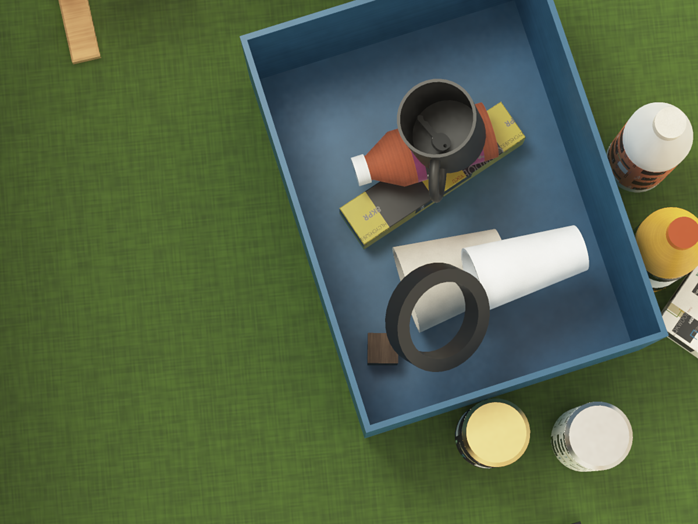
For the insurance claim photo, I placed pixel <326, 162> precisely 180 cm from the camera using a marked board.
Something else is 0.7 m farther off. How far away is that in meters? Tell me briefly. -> Going by the figure you gave, it's 2.5 m.
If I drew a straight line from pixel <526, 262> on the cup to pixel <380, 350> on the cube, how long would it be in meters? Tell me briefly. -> Straight line: 0.19 m.
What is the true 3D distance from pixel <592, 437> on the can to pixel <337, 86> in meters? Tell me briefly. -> I get 0.45 m.
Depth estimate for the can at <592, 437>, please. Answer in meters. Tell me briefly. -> The depth is 1.65 m.
